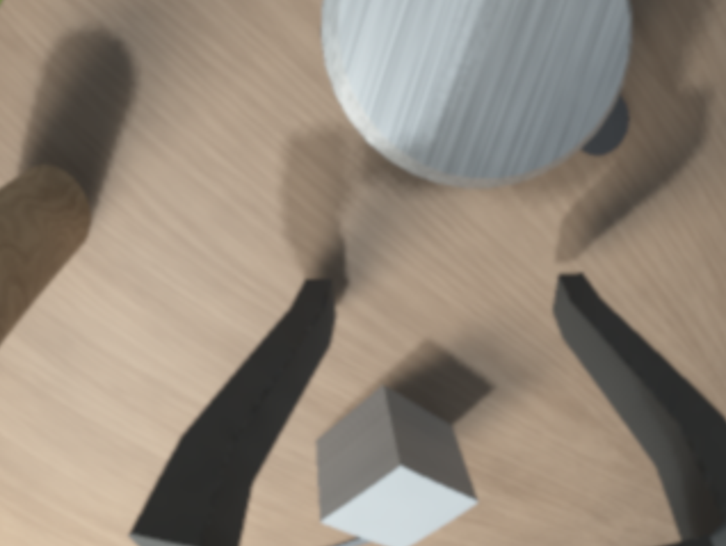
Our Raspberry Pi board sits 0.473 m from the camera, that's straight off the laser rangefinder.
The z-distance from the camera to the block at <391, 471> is 0.163 m.
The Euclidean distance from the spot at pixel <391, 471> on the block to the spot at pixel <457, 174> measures 0.104 m.
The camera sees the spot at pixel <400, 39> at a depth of 0.105 m.
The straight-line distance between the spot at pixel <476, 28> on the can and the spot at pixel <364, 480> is 0.152 m.
